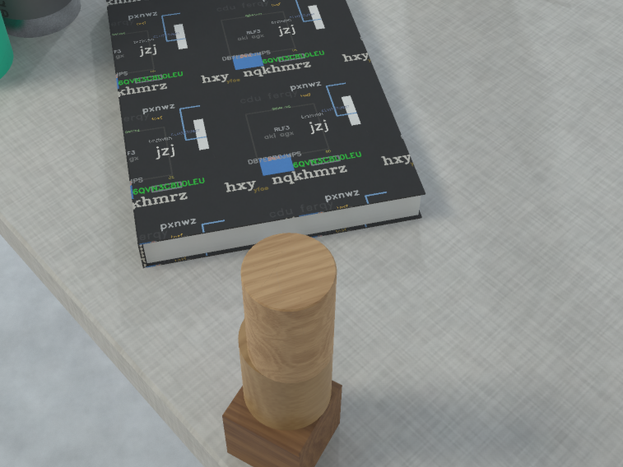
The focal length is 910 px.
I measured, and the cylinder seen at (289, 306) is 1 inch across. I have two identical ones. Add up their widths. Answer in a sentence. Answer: That comes to 2 inches.
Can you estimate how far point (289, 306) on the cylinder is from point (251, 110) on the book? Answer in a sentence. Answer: A string stretched from point (251, 110) on the book to point (289, 306) on the cylinder would measure 7.4 inches.
